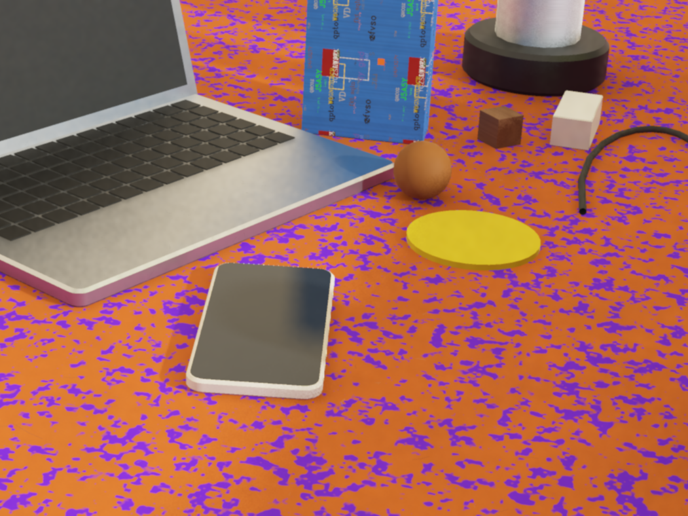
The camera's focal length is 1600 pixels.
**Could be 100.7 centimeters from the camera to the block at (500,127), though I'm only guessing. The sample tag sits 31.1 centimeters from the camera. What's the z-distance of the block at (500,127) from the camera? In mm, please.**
Maybe 1186mm.

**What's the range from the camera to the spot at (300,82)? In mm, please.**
Somewhere near 1310mm.

